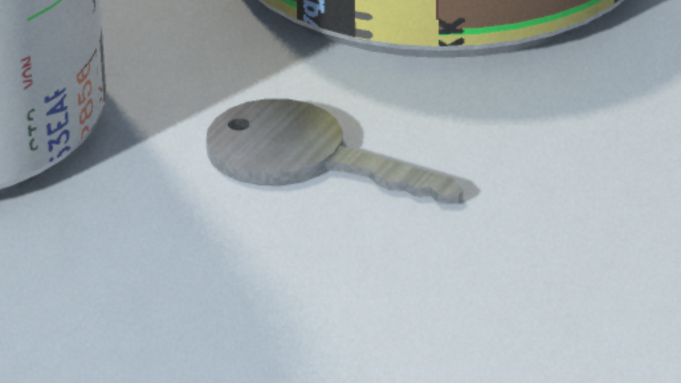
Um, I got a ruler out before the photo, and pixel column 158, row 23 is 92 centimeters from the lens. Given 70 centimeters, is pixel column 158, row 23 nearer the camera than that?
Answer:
No
